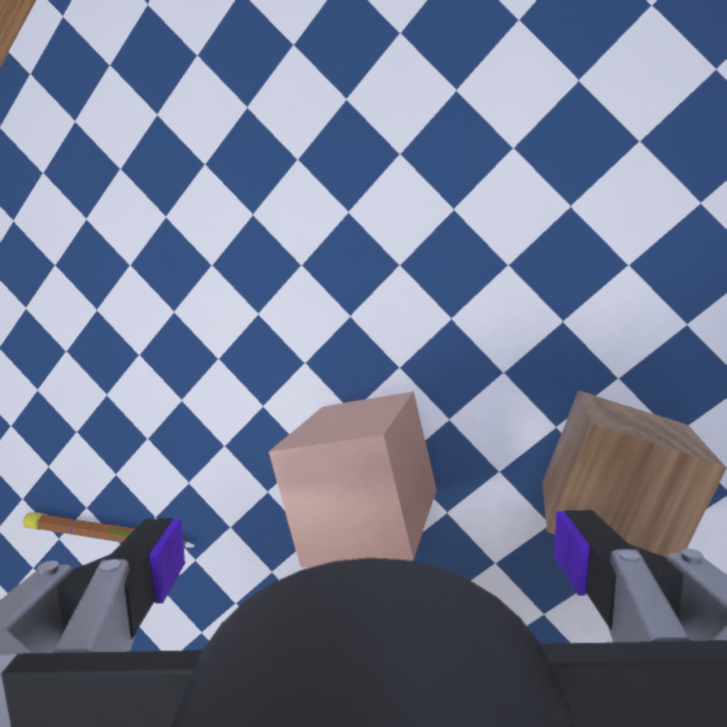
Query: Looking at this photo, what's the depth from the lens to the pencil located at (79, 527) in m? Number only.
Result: 0.284
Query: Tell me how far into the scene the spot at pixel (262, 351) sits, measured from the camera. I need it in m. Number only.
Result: 0.244
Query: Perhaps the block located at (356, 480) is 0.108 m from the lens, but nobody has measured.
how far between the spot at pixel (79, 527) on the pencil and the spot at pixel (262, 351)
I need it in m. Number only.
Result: 0.14
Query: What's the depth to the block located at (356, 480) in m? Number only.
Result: 0.185
